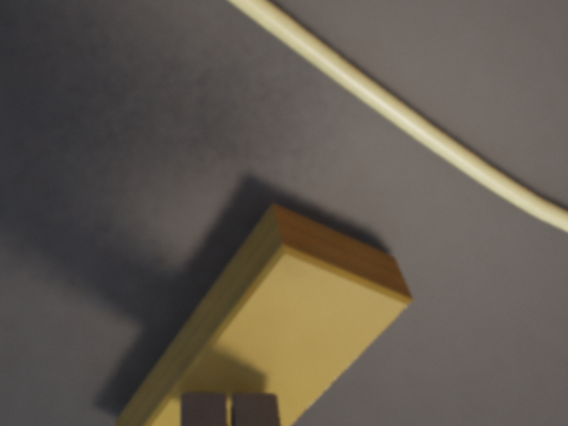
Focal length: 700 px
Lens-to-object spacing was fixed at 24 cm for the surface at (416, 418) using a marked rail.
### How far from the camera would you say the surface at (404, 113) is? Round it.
17 cm

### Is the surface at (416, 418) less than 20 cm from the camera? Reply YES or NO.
NO

